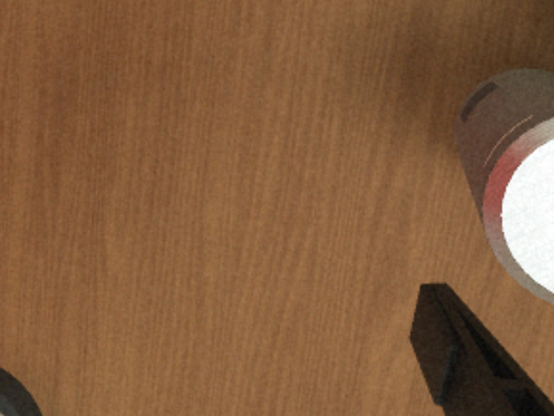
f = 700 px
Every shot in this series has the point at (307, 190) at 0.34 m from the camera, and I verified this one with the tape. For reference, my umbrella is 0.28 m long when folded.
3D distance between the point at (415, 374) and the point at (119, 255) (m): 0.153
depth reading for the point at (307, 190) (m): 0.34
